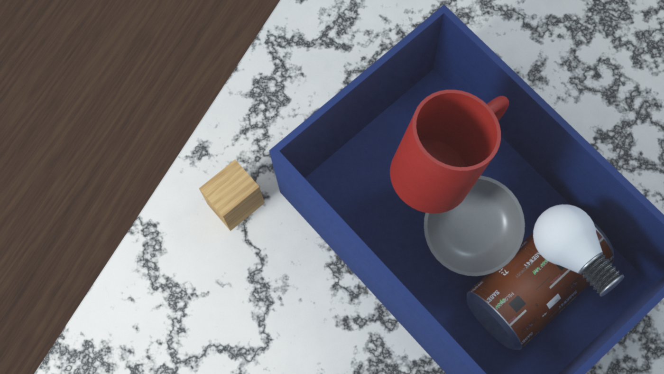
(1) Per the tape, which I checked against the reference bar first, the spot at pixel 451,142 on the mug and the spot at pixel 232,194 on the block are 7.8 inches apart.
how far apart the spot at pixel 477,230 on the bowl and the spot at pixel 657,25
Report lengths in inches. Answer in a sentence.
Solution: It comes to 11.6 inches.
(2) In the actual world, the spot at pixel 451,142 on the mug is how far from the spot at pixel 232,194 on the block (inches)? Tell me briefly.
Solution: Straight line: 7.8 inches.
